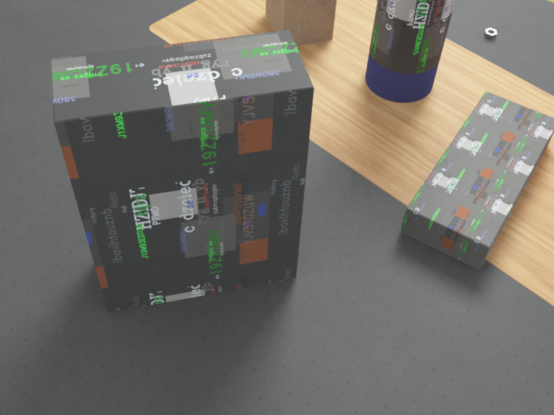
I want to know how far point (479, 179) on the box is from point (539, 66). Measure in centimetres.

Roughly 24.4cm.

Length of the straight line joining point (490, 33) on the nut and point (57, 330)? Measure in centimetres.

Roughly 59.3cm.

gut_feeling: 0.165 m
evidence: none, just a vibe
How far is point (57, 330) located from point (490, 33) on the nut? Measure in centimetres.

Roughly 59.3cm.

